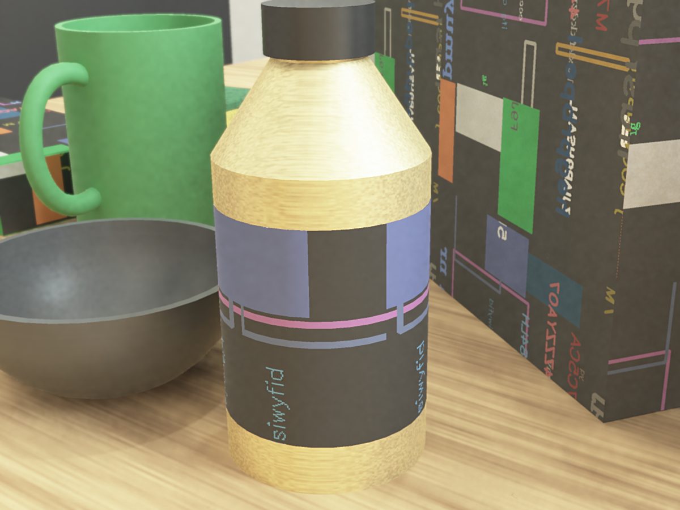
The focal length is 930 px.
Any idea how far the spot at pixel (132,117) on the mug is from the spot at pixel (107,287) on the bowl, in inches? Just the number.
3.9
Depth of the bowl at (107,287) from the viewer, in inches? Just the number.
14.4
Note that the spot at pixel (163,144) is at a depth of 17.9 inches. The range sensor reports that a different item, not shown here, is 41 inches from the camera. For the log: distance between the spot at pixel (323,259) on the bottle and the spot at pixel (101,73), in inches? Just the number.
9.4
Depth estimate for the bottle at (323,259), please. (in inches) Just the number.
9.7
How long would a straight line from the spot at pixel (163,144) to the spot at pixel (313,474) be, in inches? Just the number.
9.2
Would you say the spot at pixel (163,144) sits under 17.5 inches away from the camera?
No
